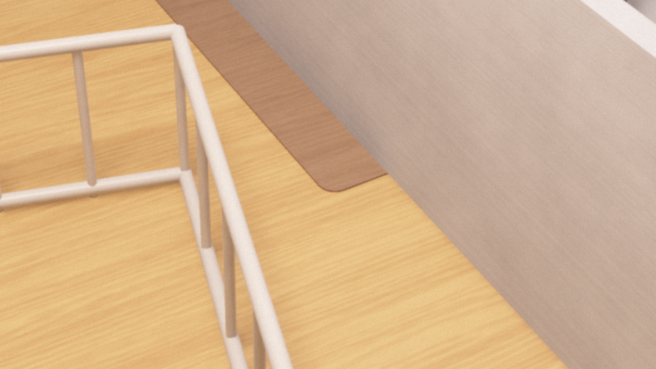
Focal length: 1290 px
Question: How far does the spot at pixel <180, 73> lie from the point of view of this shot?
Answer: Looks like 598 mm.

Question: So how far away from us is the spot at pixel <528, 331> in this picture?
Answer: About 577 mm.

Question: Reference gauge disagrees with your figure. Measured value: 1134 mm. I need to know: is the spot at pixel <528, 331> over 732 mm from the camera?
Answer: yes

